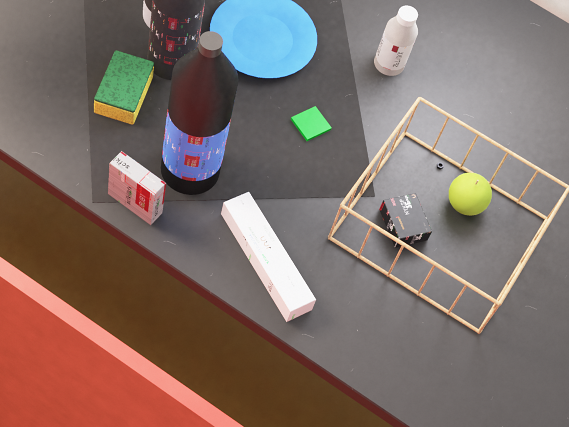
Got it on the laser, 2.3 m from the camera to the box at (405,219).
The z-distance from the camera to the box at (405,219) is 2.3 m.
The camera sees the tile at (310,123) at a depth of 2.4 m.
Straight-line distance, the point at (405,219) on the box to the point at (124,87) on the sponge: 0.6 m.
